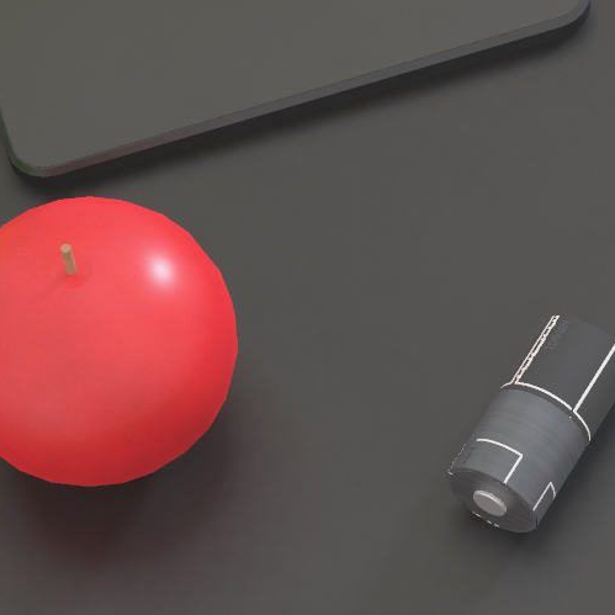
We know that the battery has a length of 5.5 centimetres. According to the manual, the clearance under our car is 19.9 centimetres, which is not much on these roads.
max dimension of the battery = 5.5 centimetres
